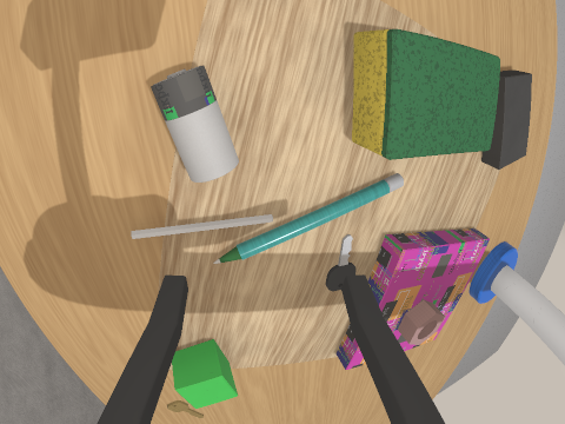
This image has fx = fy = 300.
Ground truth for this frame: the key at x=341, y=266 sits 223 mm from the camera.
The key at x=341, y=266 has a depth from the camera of 223 mm.
